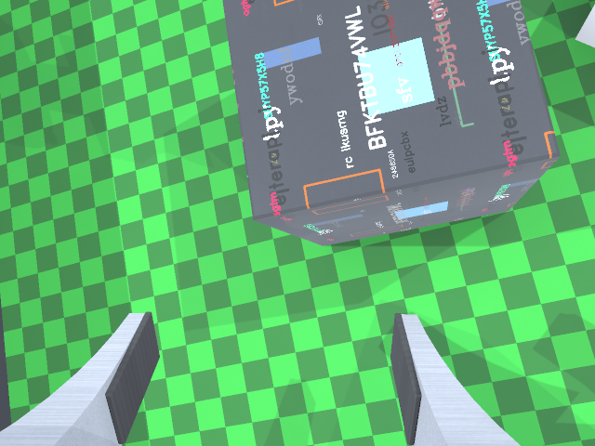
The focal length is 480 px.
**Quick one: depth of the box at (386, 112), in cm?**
11.5 centimeters

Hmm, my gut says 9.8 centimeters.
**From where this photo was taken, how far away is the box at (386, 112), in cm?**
11.5 centimeters

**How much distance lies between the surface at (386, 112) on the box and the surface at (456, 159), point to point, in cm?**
2 centimeters

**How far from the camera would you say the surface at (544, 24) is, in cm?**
18.3 centimeters

